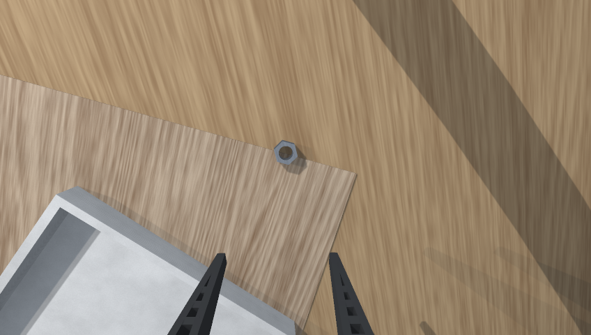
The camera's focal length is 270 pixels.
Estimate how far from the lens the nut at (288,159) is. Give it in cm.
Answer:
24.4 cm.
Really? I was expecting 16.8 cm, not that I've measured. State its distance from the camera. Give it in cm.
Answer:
24.4 cm.
